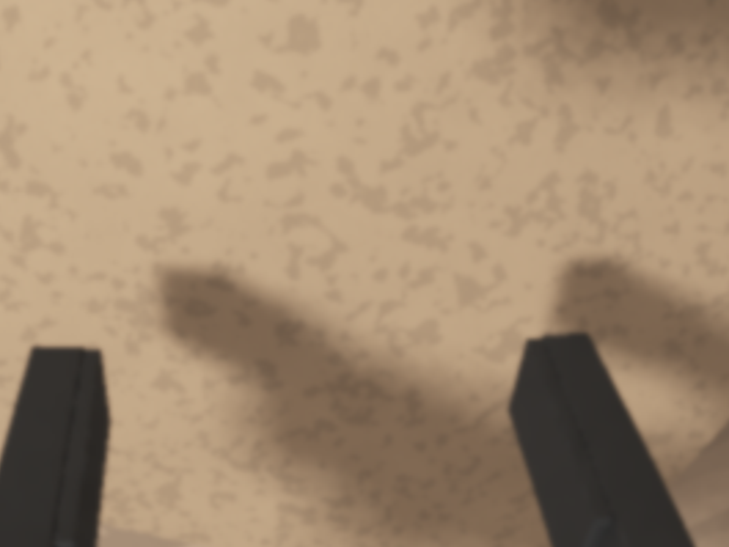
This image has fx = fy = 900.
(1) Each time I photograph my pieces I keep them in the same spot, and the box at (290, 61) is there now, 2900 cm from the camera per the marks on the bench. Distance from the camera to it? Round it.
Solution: Roughly 10 cm. The 2900 cm figure must have the wrong number or unit.
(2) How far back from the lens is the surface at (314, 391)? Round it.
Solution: approximately 14 cm
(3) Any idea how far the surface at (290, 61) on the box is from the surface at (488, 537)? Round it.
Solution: approximately 10 cm
